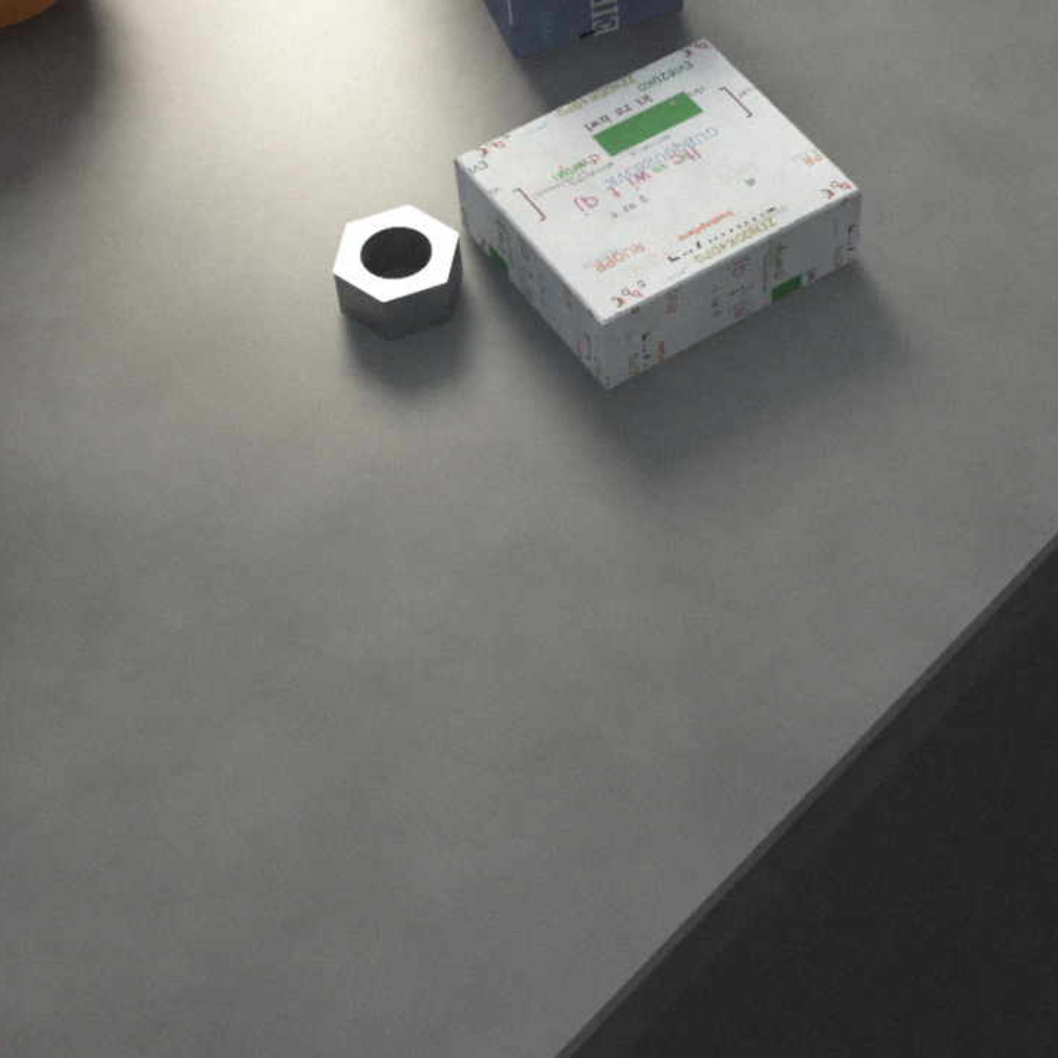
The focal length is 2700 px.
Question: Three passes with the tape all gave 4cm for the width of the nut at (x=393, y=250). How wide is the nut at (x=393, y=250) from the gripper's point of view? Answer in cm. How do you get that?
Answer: Actual size ≈ 4.0 cm, as given
No estimate is needed, so the answer is 4.0 cm.
